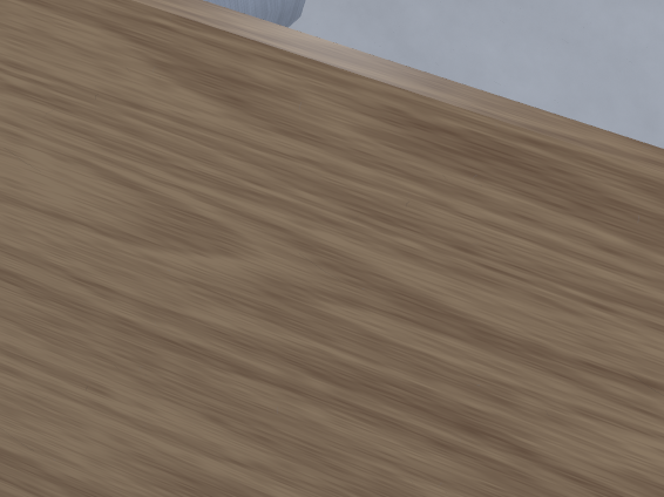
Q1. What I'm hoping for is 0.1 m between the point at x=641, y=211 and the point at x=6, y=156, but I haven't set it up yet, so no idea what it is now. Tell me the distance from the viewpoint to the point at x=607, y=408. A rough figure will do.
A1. The distance from the camera to the point at x=607, y=408 is 1.3 m.

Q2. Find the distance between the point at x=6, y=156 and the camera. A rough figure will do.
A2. The camera sees the point at x=6, y=156 at a depth of 1.4 m.

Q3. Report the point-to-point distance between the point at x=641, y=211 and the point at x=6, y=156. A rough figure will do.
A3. The distance from the point at x=641, y=211 to the point at x=6, y=156 is 0.3 m.

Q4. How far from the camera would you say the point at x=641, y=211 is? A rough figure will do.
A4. The distance between the lens and the point at x=641, y=211 is 1.2 m.

